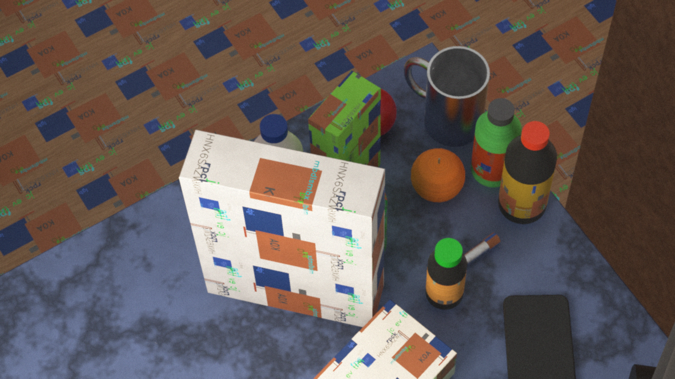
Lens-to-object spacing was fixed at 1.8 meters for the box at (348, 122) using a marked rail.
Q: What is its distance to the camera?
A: 1.8 meters
